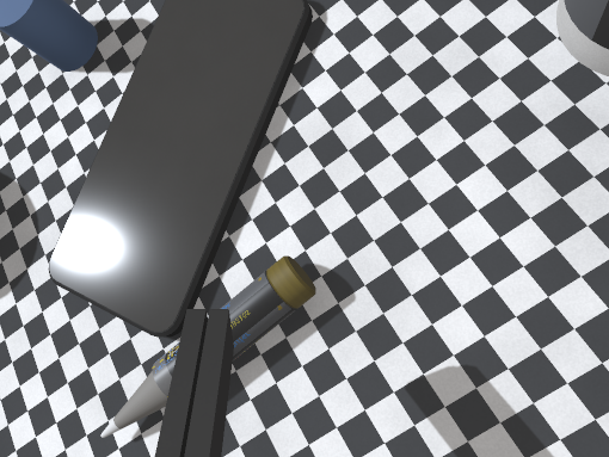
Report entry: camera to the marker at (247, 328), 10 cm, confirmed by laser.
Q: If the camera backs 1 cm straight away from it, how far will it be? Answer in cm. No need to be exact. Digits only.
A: 11
